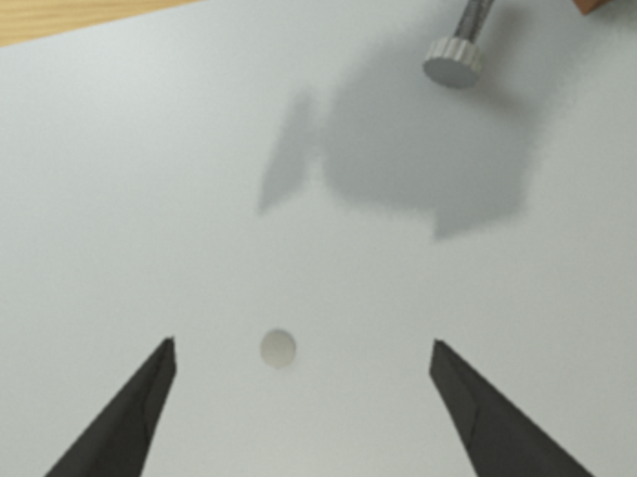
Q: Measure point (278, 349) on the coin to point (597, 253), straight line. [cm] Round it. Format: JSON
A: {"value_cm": 17}
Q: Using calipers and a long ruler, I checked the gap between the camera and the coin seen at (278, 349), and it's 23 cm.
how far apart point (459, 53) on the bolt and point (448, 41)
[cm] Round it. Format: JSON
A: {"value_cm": 1}
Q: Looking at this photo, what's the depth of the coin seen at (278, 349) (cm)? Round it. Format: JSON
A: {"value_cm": 23}
